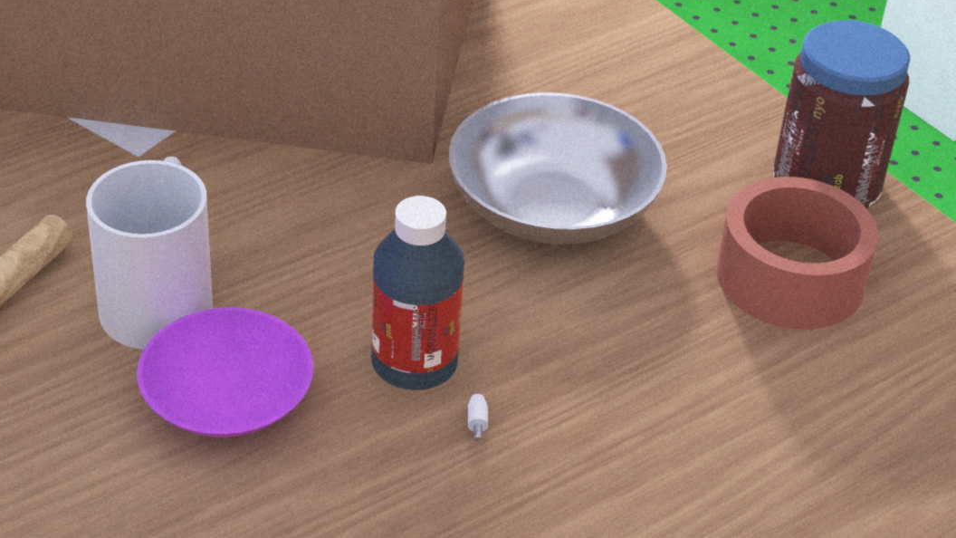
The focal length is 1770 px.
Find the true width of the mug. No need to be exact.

~7 centimeters.

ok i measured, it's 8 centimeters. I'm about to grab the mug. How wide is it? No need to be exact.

8 centimeters.

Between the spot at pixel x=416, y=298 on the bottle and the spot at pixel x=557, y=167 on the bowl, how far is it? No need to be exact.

~28 centimeters.

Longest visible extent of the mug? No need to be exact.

~12 centimeters.

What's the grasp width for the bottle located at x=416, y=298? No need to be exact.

~6 centimeters.

